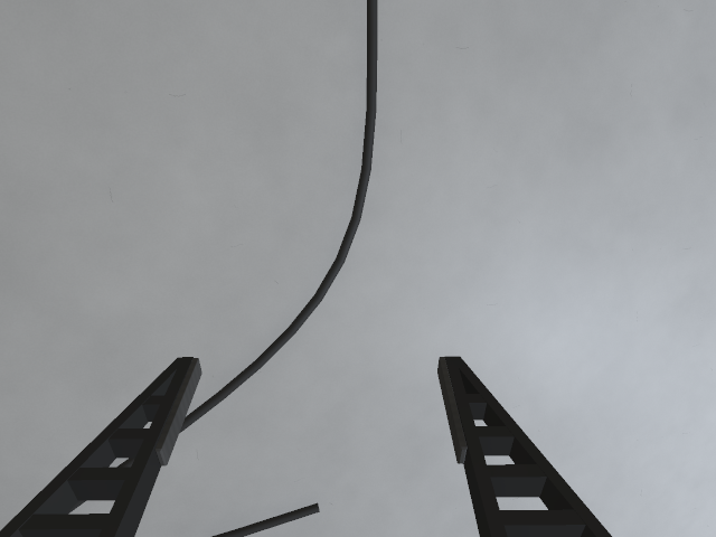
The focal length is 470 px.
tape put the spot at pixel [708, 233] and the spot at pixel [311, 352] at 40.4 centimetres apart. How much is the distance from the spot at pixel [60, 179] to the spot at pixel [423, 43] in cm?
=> 27.2
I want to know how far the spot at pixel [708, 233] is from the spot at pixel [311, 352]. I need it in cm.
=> 40.4
